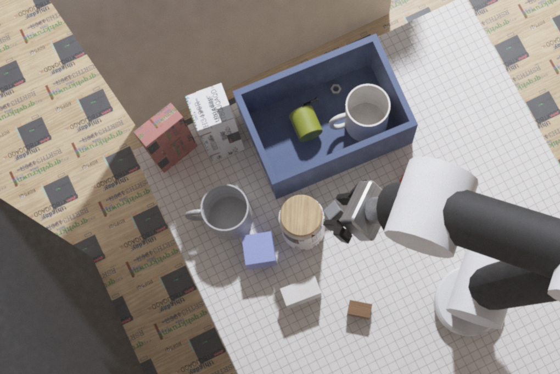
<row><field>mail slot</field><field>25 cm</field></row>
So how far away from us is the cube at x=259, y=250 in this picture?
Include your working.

True size: about 5.8 cm
Endpoints: (244, 252), (274, 248)
Size in the image = sqrt((274 - 244)^2 + (252 - 248)^2) = 30 px
Focal length: about 900 px
Distance from the camera = focal length * true size / size in the image = 900 * 5.8 / 30 = 174.0 cm
